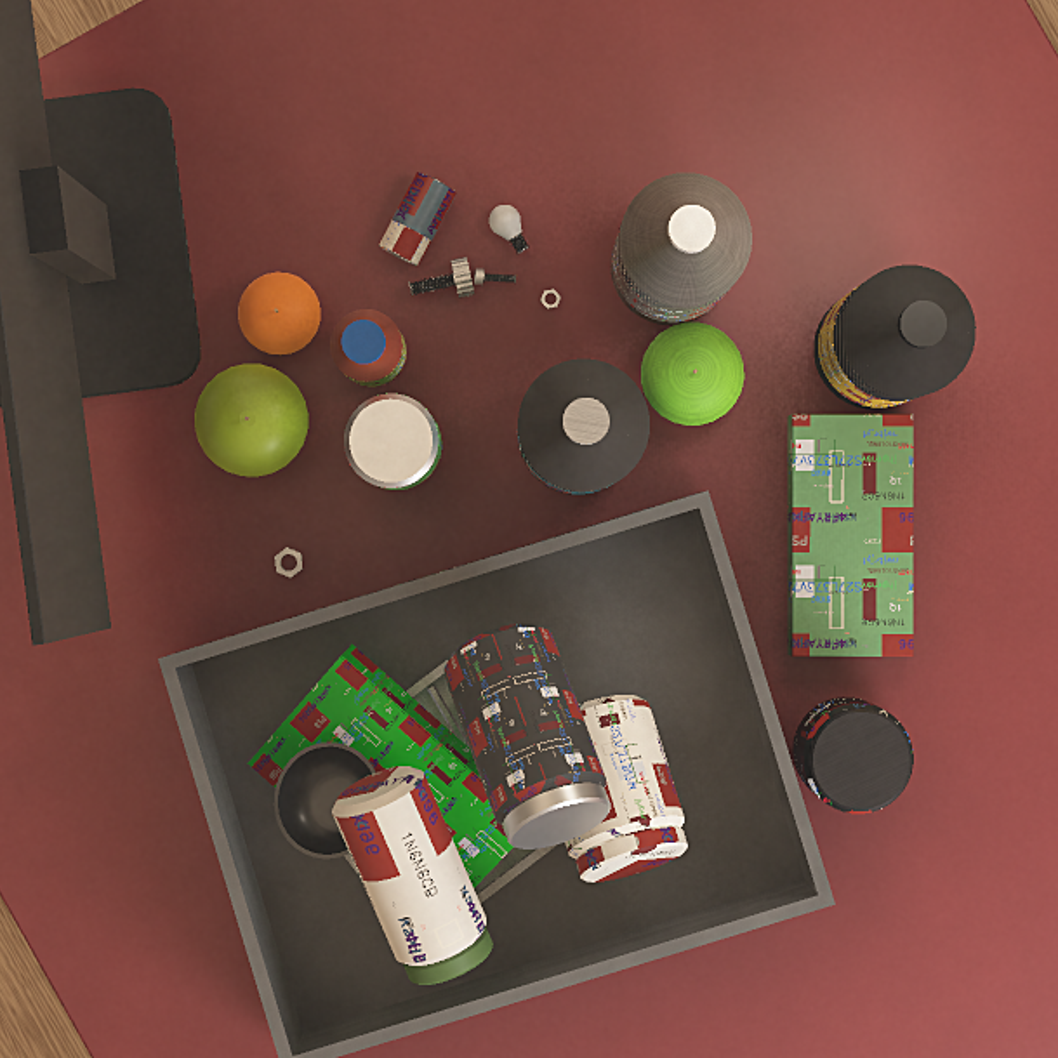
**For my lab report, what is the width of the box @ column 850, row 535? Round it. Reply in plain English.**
Maybe 0.1m.

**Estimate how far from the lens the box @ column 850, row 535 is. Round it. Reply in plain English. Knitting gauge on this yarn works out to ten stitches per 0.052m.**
I'd say 2.5m.

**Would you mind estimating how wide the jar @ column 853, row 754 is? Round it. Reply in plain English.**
Approximately 0.1m.

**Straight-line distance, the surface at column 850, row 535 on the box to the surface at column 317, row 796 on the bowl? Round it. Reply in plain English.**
Around 0.4m, point to point.

